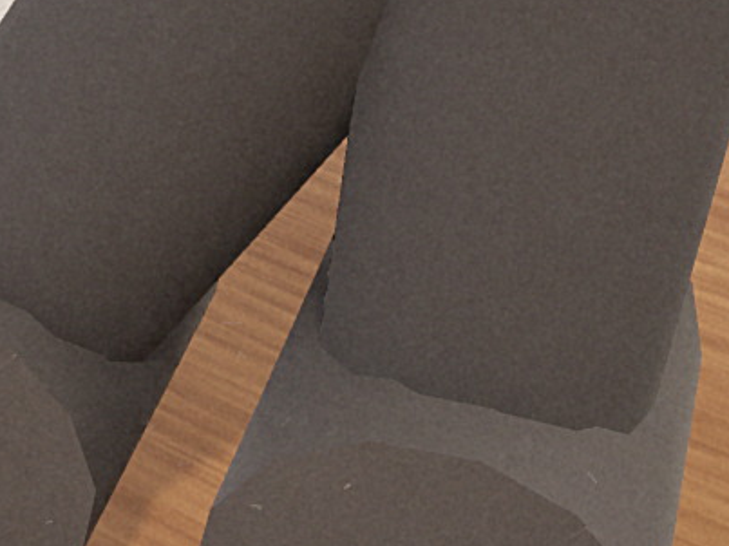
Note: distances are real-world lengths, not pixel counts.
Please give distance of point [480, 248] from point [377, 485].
Measured point to point, point [480, 248] and point [377, 485] are 2.2 inches apart.
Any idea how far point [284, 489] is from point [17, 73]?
A straight line from point [284, 489] to point [17, 73] would be 4.2 inches long.
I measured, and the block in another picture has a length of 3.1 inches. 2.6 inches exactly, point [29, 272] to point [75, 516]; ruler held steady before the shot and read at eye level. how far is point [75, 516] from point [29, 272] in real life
The vector from point [29, 272] to point [75, 516] has a length of 2.6 inches.
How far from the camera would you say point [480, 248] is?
Relative to the camera, point [480, 248] sits at a depth of 15.2 inches.
